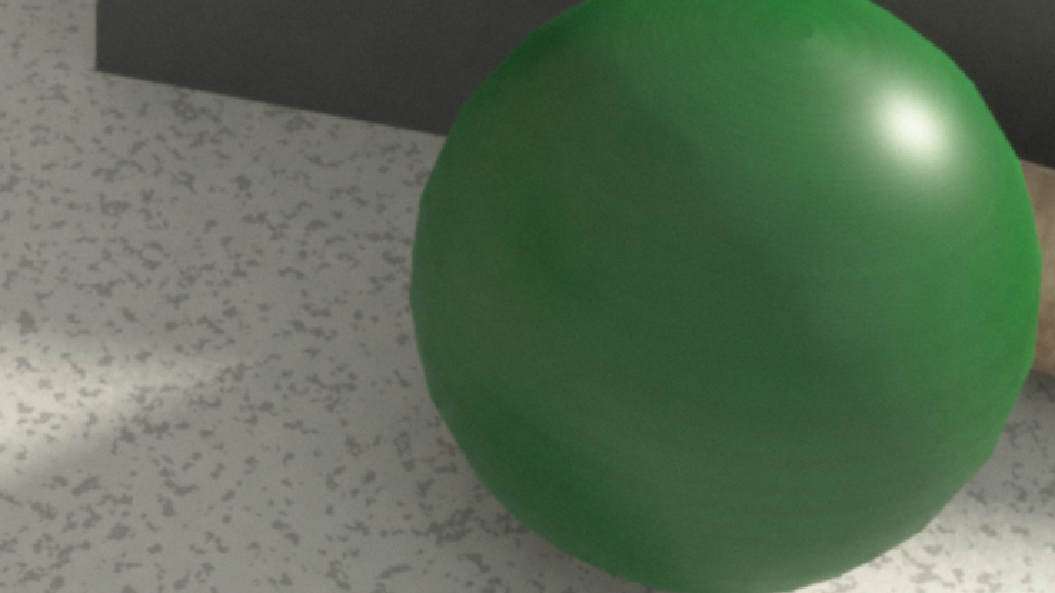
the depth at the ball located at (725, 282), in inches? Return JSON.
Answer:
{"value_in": 7.4}
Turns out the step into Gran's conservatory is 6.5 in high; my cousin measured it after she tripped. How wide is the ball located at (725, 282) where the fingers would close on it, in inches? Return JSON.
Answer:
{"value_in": 2.5}
